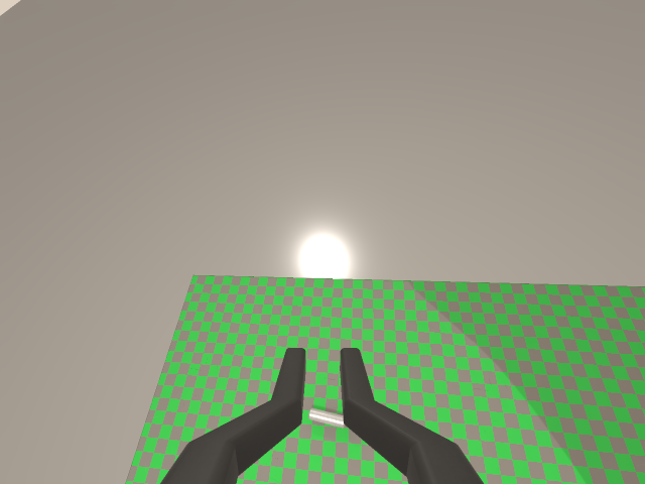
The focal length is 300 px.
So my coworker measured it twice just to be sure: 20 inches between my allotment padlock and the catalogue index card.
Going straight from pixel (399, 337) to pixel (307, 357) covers 5 inches.
